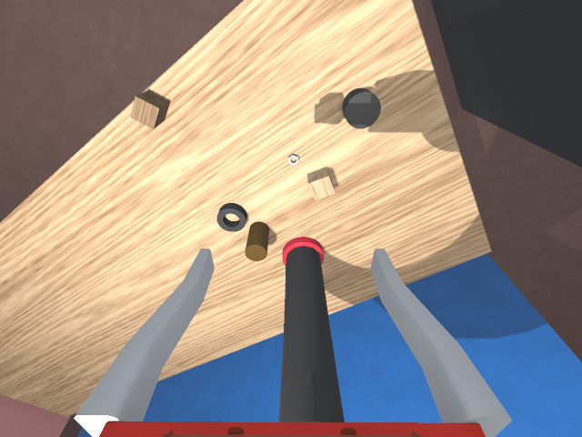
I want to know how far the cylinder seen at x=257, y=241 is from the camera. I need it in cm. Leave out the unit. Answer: 49.6
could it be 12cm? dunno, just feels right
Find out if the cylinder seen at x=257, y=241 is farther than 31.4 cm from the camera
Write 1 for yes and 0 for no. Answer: 1
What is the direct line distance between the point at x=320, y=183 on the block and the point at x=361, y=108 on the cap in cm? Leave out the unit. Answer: 12.9
